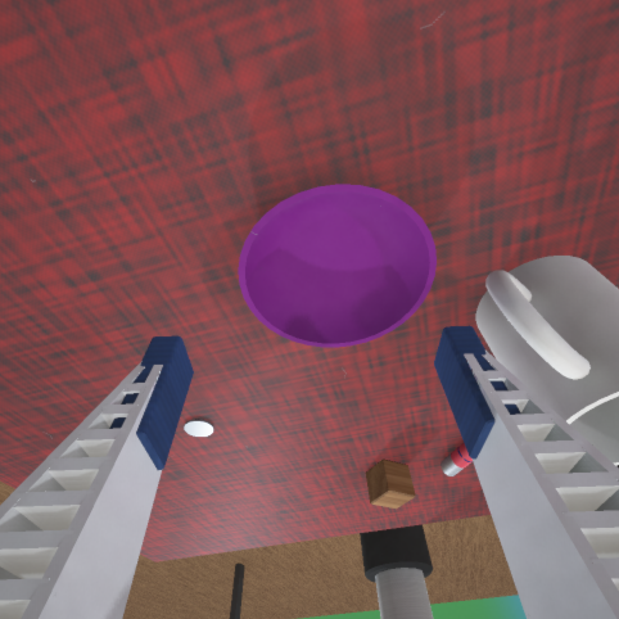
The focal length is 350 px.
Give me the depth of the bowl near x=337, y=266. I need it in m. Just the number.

0.175

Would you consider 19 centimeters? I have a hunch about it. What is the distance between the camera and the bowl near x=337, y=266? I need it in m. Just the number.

0.175

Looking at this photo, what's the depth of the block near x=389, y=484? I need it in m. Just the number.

0.297

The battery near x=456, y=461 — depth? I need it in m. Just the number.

0.297

